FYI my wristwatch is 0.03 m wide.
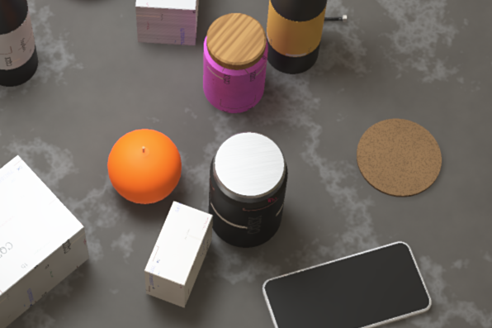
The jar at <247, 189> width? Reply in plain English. Roughly 0.07 m.
